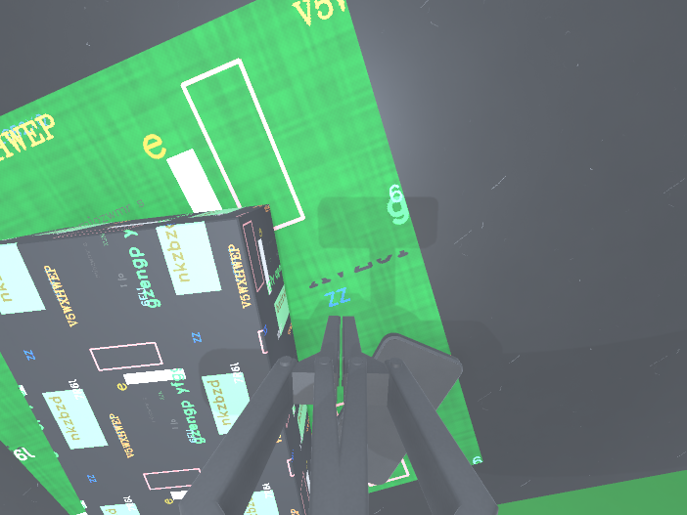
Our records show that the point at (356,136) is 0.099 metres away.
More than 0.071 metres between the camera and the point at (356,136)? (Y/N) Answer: Y
